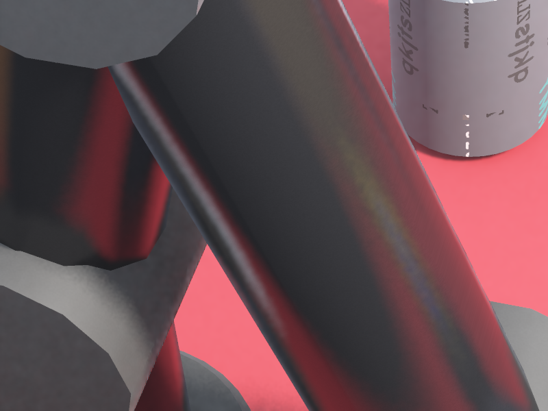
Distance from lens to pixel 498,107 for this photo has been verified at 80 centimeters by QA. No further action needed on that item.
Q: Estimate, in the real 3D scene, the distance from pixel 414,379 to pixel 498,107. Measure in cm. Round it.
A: 27
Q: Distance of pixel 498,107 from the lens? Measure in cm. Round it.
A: 80
